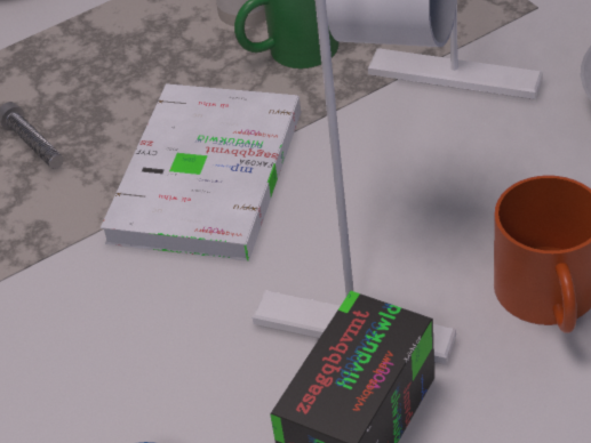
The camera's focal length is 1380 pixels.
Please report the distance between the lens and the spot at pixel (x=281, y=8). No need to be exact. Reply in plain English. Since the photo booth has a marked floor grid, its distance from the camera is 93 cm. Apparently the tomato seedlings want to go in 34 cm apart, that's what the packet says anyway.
The depth is 93 cm.
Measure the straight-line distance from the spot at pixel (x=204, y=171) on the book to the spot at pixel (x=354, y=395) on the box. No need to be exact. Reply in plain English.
It comes to 23 cm.
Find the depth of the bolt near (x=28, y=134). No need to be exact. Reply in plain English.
92 cm from the camera.
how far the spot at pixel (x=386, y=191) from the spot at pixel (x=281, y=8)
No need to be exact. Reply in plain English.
Straight line: 15 cm.
